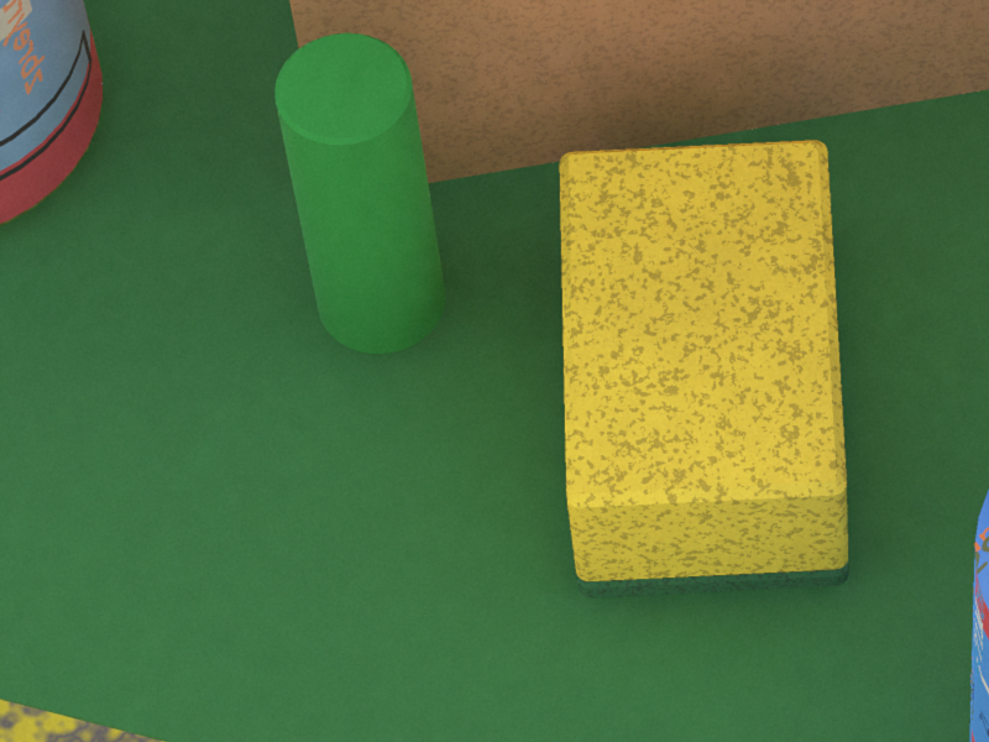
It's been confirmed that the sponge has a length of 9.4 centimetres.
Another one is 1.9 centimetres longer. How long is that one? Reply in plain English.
Going by the figure you gave, it's 11.3 centimetres.
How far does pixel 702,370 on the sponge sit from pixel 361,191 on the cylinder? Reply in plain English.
Straight line: 7.8 centimetres.
